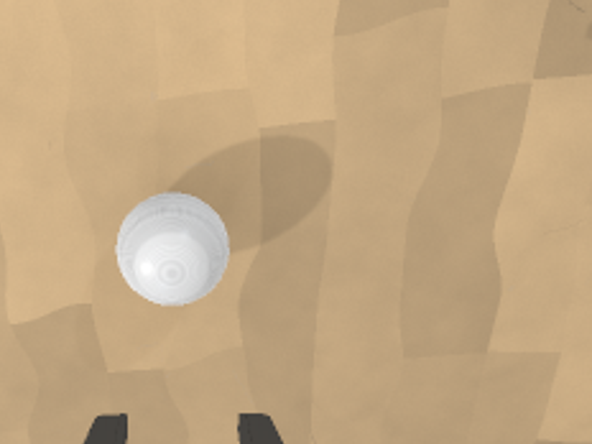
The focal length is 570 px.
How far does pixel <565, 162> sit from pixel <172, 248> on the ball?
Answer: Roughly 159 mm.
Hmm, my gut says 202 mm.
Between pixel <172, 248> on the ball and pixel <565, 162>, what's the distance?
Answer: Roughly 159 mm.
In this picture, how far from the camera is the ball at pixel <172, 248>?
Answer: Roughly 190 mm.
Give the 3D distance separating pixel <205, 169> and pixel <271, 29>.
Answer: Roughly 55 mm.
